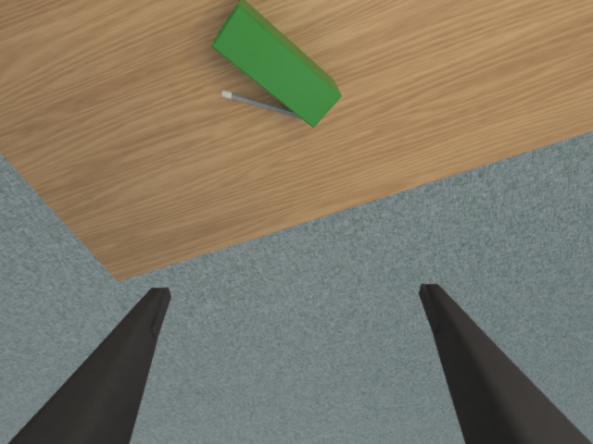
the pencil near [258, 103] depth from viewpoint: 37.5 cm
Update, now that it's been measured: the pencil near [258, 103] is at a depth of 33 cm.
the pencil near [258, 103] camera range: 33 cm
